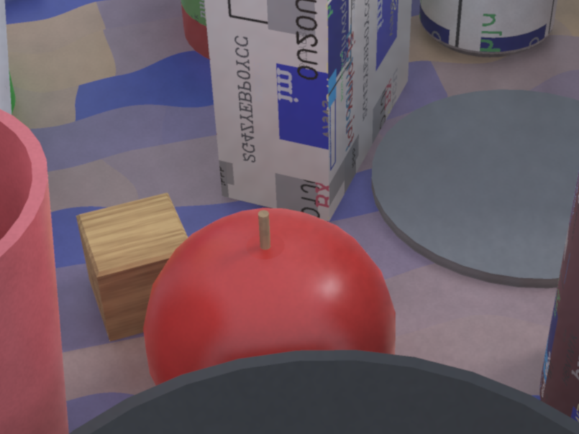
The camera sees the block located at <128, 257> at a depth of 303 mm.
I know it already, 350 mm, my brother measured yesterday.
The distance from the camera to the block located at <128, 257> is 350 mm.
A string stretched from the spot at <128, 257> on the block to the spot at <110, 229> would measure 16 mm.
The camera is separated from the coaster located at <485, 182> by 416 mm.
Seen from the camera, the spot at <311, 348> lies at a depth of 287 mm.
